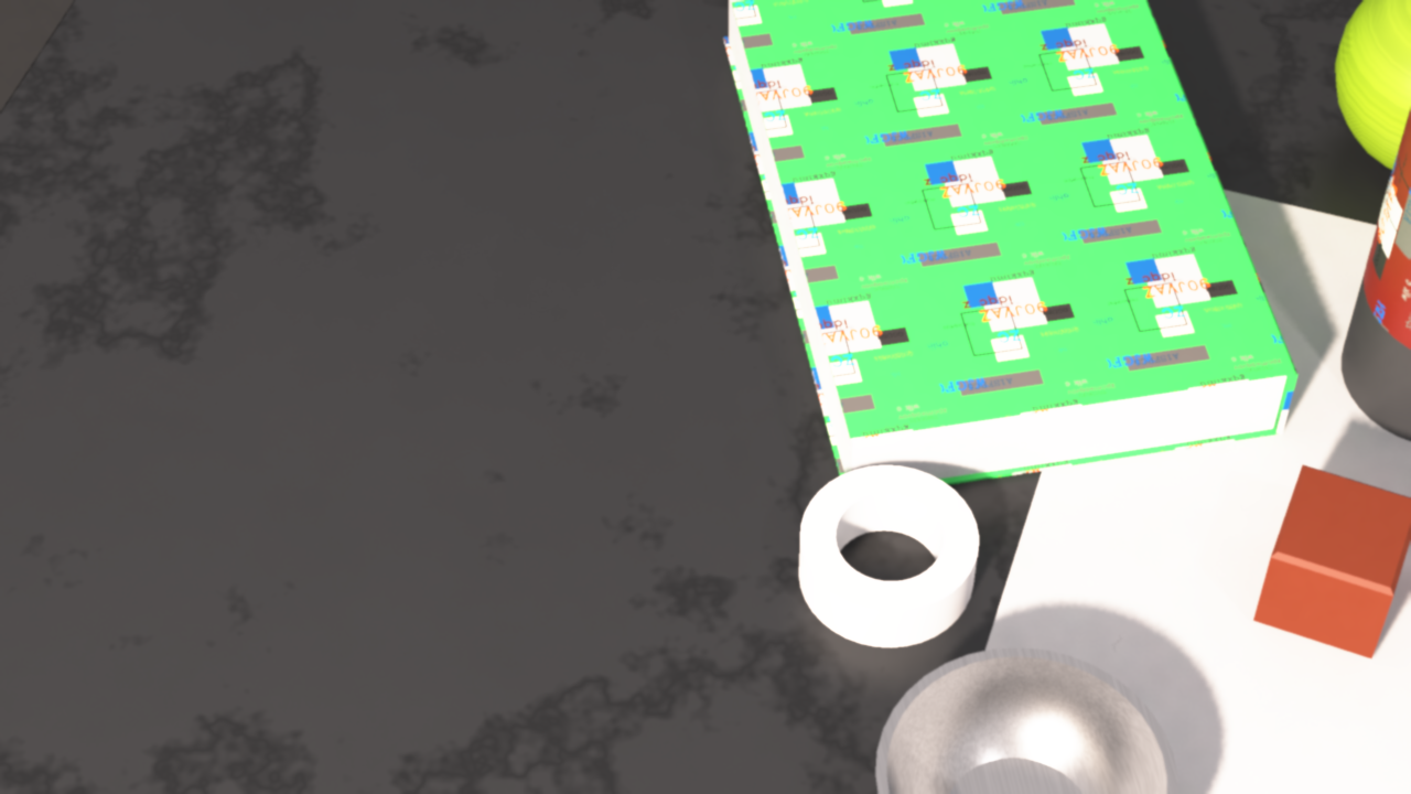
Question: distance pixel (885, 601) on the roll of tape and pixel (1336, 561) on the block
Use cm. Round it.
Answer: 13

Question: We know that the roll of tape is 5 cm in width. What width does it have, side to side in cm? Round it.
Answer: 5

